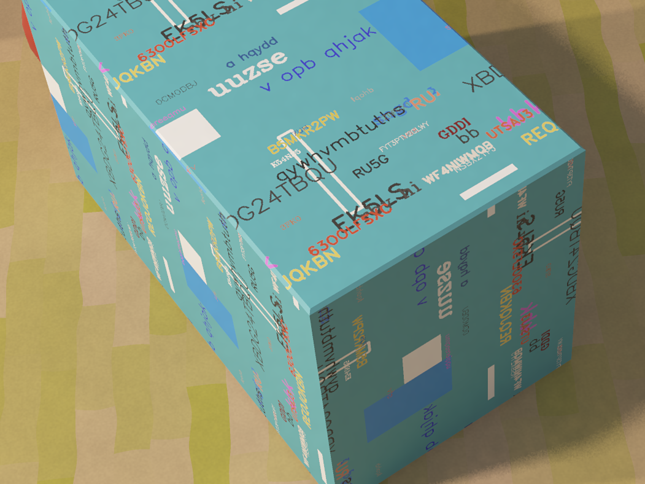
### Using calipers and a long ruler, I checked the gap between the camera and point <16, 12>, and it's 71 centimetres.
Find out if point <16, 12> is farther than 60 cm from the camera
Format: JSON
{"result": true}

